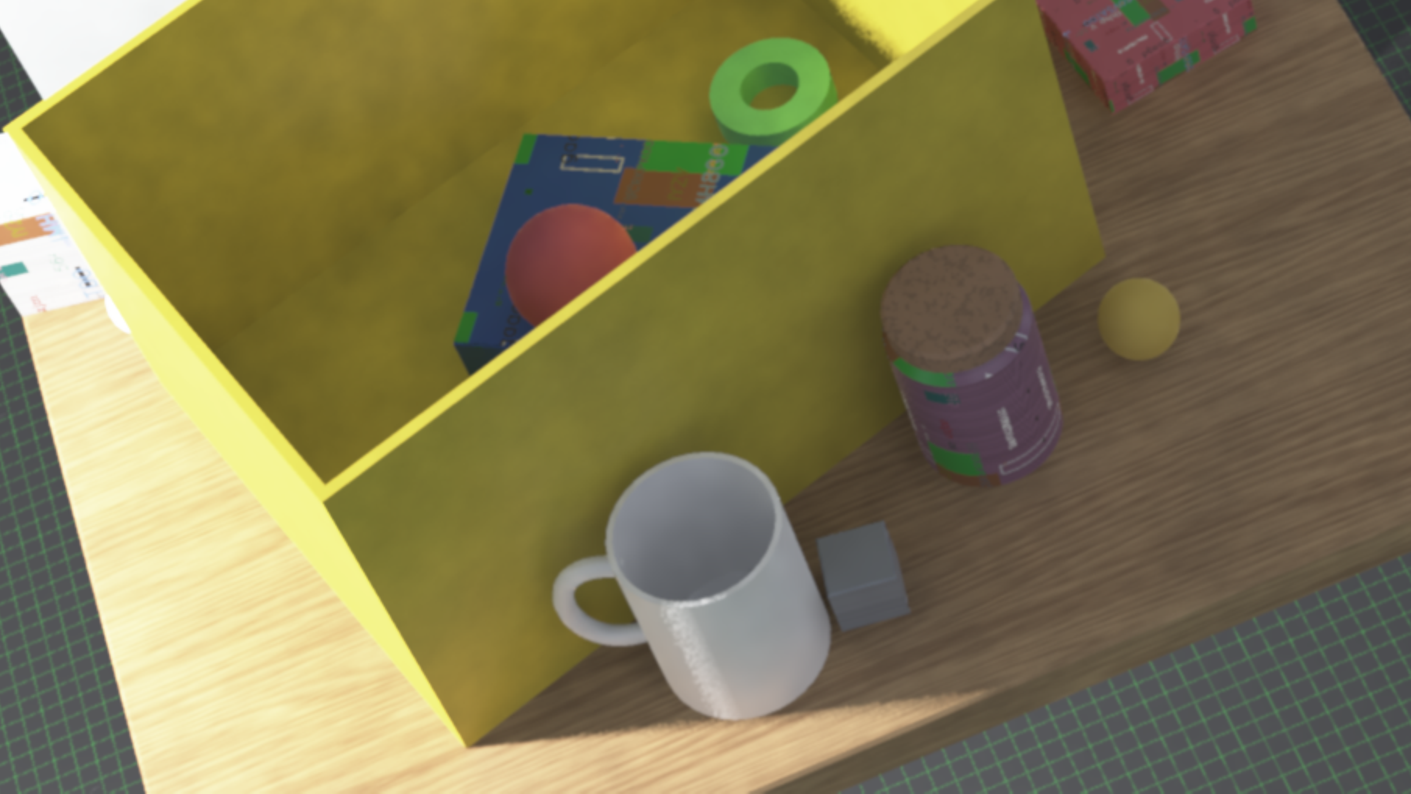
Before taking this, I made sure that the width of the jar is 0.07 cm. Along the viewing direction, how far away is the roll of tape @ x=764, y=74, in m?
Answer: 2.02 metres
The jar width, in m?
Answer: Roughly 0.07 metres. The 0.07 cm figure must have the wrong number or unit.
